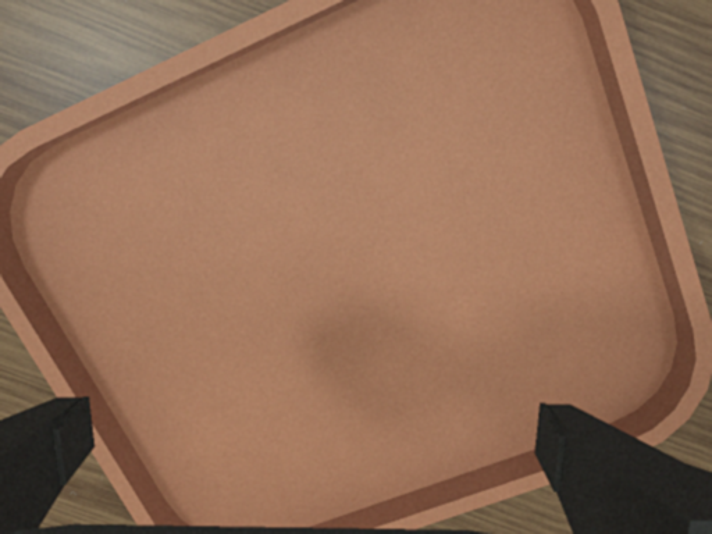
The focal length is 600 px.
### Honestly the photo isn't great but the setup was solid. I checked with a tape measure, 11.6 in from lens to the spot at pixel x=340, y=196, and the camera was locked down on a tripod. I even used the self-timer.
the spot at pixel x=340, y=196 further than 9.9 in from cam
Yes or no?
Yes

